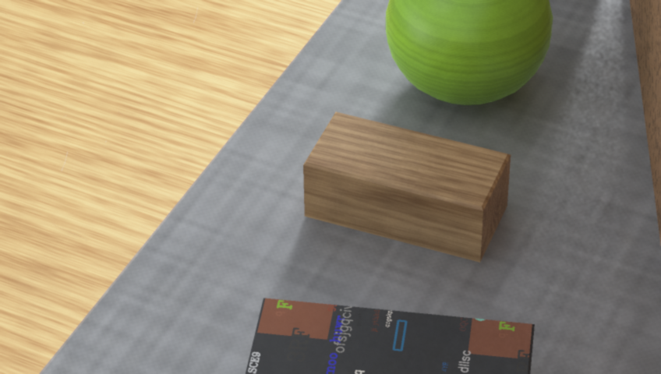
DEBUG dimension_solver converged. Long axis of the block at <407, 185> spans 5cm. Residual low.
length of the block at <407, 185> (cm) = 5
